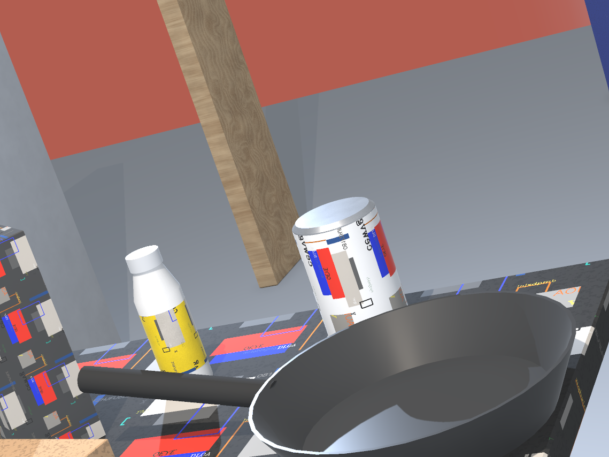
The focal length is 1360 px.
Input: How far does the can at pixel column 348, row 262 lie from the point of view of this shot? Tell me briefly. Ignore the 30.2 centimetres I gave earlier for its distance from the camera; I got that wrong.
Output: Maybe 112.7 centimetres.
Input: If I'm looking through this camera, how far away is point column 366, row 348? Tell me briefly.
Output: About 106.6 centimetres.
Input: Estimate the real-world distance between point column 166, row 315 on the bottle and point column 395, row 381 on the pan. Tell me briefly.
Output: 22.7 centimetres or so.
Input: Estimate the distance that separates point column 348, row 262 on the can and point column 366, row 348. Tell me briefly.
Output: They're about 9.1 centimetres apart.
